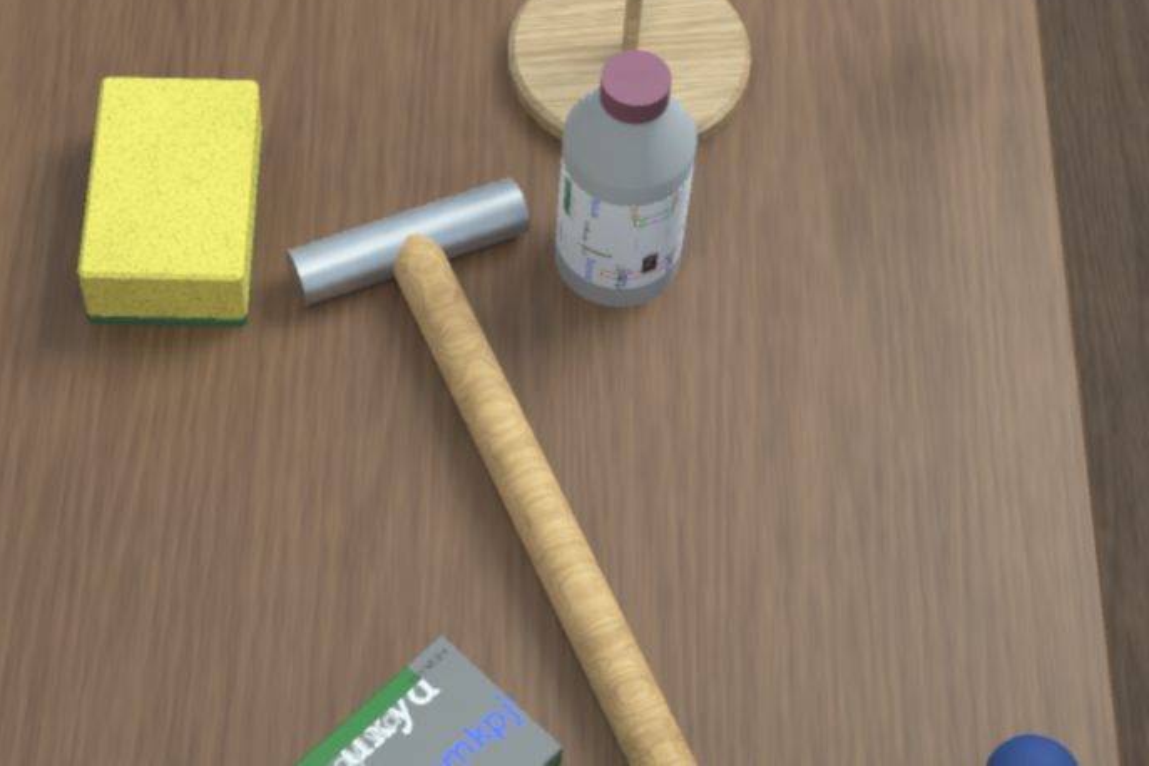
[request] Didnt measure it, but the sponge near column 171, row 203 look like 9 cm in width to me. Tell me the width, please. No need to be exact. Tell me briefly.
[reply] Close to 8 cm.
